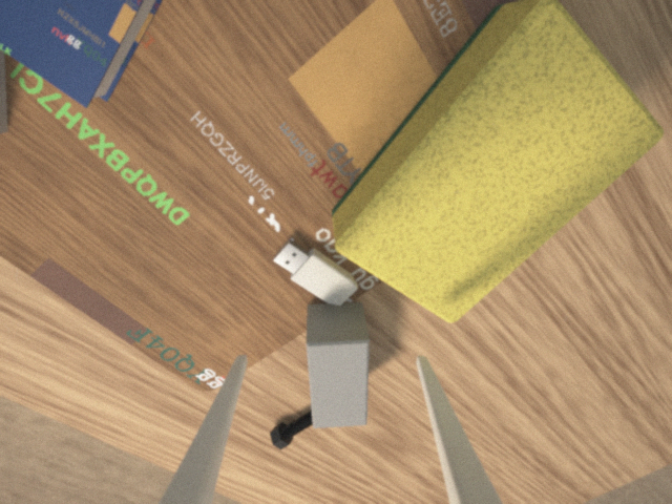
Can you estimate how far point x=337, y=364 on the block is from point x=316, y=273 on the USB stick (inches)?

1.7 in

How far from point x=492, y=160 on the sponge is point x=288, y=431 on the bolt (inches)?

7.6 in

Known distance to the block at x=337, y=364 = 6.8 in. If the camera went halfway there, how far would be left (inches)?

3.4 in

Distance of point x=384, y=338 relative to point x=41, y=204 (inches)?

6.8 in

